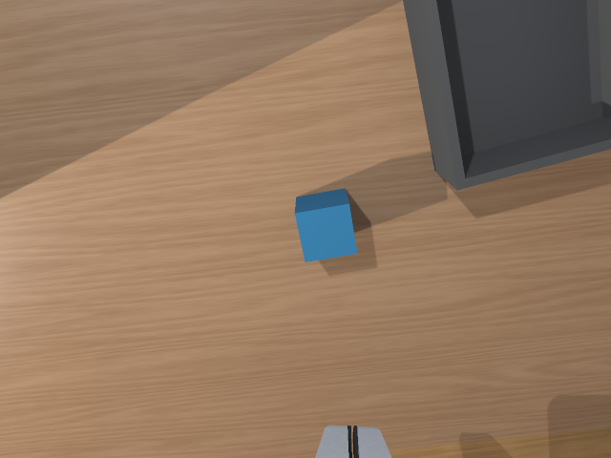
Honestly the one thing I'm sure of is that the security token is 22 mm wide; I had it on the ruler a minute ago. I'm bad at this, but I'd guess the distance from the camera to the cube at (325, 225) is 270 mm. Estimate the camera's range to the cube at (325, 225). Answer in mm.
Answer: 225 mm
